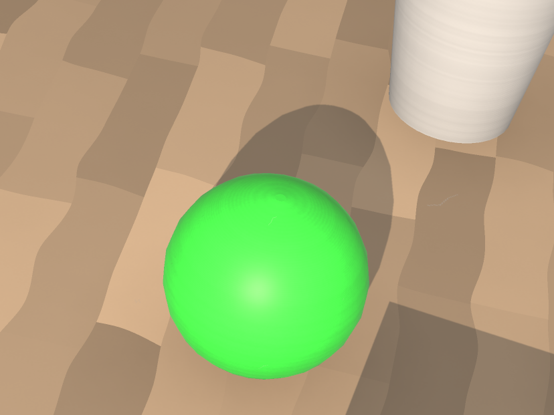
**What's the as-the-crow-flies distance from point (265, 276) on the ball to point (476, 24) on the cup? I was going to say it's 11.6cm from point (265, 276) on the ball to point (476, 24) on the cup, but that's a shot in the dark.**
Around 16.5cm

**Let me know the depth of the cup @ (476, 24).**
Around 54.9cm

